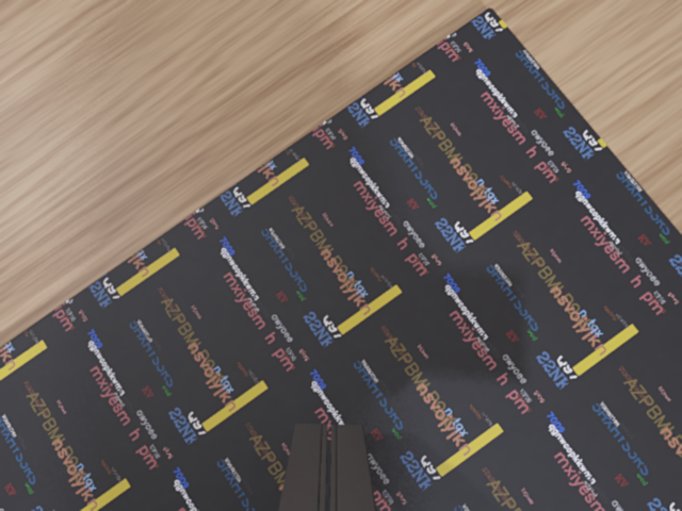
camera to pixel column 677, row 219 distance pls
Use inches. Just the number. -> 6.2
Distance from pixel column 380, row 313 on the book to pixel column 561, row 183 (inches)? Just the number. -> 2.8
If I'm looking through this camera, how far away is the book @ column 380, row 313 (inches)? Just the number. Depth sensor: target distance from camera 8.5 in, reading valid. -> 8.5
